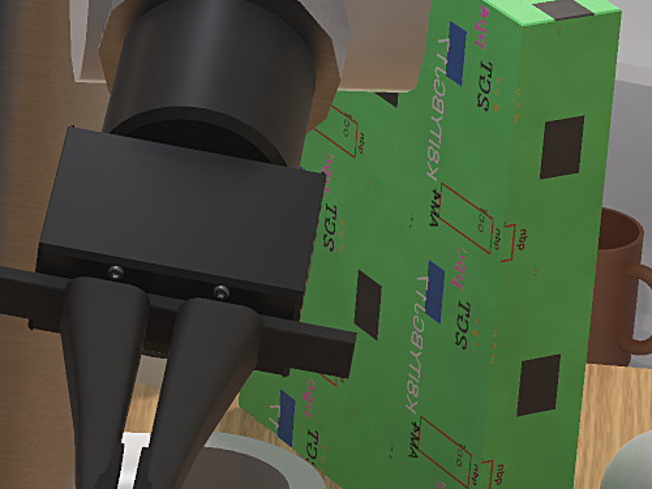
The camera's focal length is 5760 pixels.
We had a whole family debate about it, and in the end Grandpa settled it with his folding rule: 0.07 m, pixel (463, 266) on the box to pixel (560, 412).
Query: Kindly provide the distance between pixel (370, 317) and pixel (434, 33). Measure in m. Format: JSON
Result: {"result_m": 0.13}
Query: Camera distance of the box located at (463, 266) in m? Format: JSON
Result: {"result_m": 2.16}
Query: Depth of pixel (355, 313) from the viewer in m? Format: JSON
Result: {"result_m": 2.24}
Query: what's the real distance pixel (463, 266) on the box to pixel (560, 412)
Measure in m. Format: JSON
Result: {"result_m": 0.07}
